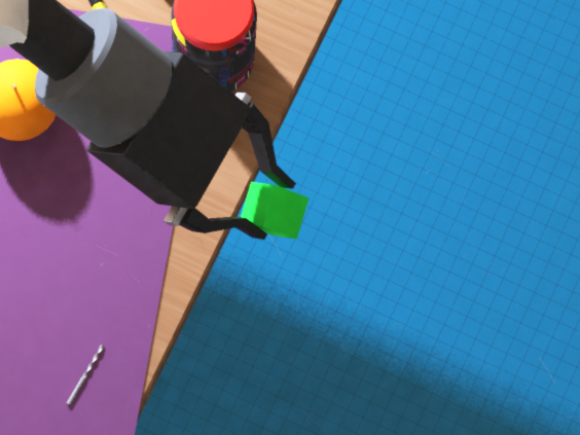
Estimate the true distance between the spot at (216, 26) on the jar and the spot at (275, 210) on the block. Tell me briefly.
I get 1 foot.
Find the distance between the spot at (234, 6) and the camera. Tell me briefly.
I'd estimate 6.4 feet.
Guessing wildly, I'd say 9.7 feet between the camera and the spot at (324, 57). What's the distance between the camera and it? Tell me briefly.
Roughly 9.5 feet.
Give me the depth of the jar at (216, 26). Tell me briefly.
I'd say 6.4 feet.
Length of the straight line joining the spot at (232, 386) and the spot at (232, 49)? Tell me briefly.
They're about 2.9 feet apart.
